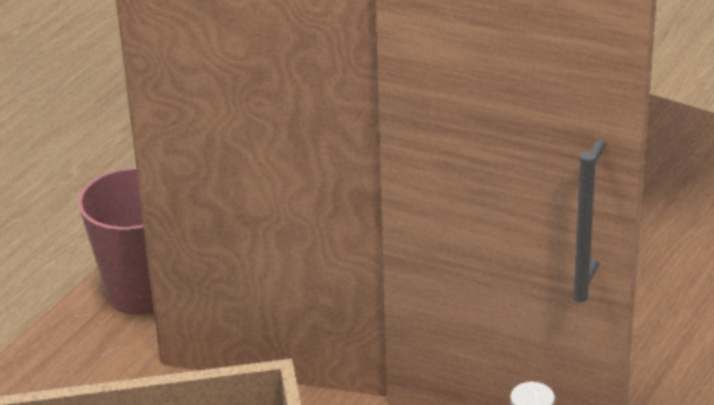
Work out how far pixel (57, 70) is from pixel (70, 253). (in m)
0.58
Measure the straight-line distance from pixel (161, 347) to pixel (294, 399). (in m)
0.18
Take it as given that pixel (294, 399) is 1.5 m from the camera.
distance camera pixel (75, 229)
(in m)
3.32
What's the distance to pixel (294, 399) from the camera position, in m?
1.5
